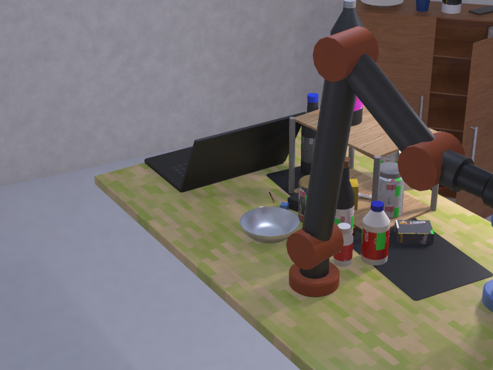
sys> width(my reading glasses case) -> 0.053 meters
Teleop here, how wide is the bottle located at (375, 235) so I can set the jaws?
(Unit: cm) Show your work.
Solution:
Distance from the camera ≈ 195.3 cm
Edge pixels: (362, 232), (389, 233)
Apparent size = sqrt((389 - 362)^2 + (233 - 232)^2) = 27 px
Focal length ≈ 850 px
Actual size = distance from the camera * apparent size / focal length = 195.3 * 27 / 850 = 6.2 cm
